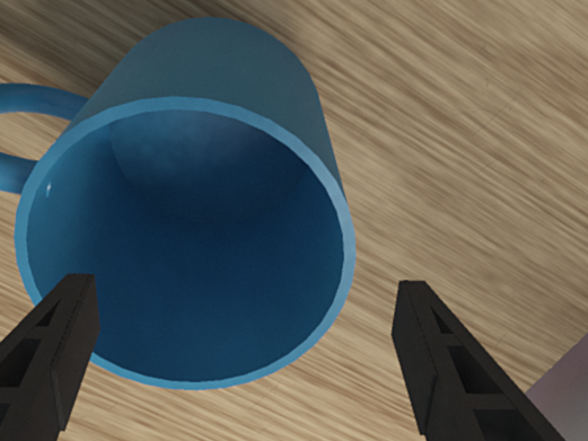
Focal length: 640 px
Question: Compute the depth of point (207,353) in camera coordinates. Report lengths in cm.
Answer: ~19.1 centimetres

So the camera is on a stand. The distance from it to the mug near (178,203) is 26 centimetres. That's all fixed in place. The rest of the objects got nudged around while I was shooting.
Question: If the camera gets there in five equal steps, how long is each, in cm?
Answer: 5.2 centimetres

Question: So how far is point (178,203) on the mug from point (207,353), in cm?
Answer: ~8.5 centimetres

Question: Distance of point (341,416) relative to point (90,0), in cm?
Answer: ~22.5 centimetres

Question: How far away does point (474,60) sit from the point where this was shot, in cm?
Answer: ~24.2 centimetres

